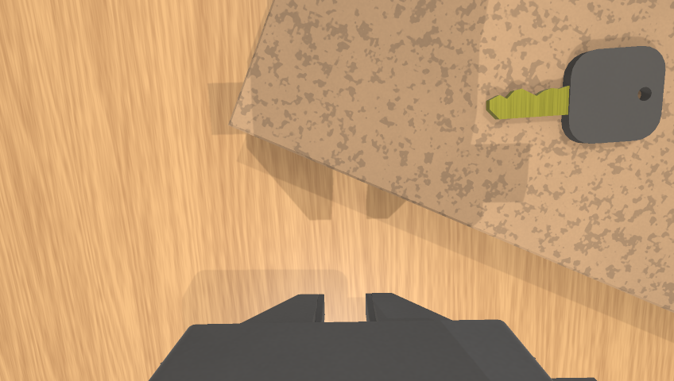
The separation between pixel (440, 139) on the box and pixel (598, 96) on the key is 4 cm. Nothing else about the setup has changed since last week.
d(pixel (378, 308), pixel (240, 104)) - 6 cm
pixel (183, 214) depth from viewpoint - 12 cm
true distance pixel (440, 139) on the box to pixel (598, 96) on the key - 4 cm
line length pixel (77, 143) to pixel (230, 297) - 7 cm
